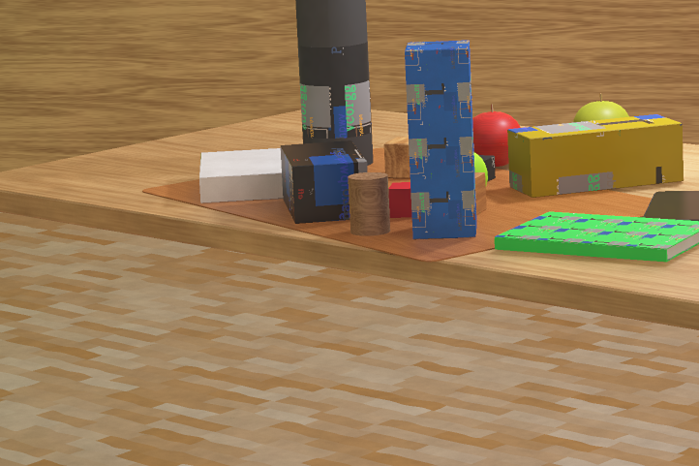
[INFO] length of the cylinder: 0.07 m
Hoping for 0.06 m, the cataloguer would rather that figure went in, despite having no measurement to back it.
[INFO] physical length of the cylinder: 0.07 m
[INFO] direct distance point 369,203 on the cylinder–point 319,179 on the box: 0.1 m
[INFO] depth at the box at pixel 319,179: 2.78 m
